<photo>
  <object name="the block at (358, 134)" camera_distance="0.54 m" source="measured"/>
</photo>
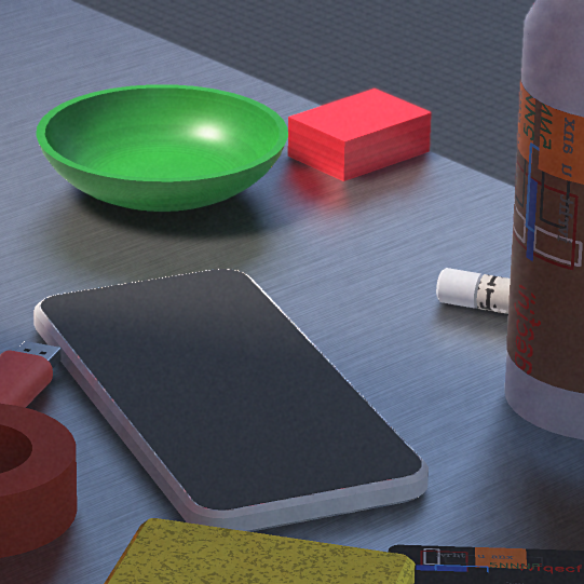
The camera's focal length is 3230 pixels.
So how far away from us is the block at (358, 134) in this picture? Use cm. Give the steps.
Depth ≈ 54.0 cm (your figure)
There's nothing to calculate: the depth is 54.0 cm.
